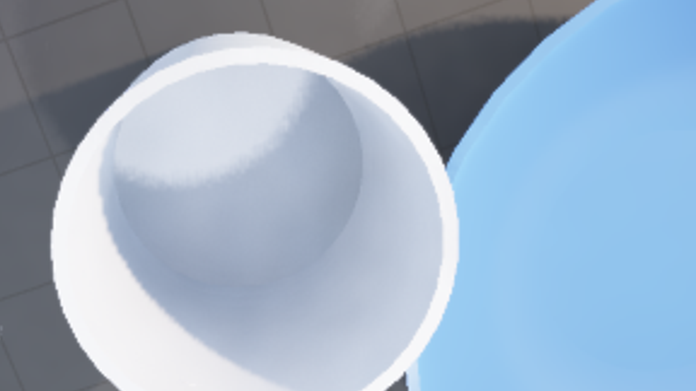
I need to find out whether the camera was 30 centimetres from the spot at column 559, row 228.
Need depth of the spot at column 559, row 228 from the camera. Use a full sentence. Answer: The z-distance from the camera to the spot at column 559, row 228 is 24 centimetres.
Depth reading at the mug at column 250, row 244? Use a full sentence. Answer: Along the camera's viewing axis, the mug at column 250, row 244 is 23 centimetres out.
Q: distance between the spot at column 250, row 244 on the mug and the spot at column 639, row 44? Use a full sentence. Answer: Going straight from the spot at column 250, row 244 on the mug to the spot at column 639, row 44 covers 12 centimetres.
